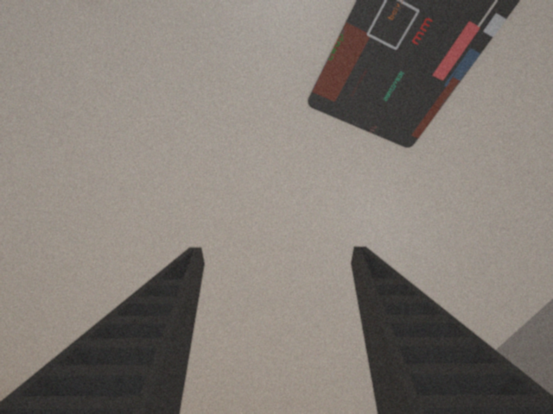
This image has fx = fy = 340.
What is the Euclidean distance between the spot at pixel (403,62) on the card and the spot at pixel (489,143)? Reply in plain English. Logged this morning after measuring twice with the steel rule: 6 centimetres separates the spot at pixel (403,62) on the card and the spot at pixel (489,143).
The spot at pixel (403,62) on the card and the spot at pixel (489,143) are 6 centimetres apart.
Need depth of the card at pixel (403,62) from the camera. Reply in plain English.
The camera depth at the card at pixel (403,62) is 13.2 centimetres.
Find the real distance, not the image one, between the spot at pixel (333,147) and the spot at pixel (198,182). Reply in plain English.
From the spot at pixel (333,147) to the spot at pixel (198,182) it is 6.6 centimetres.
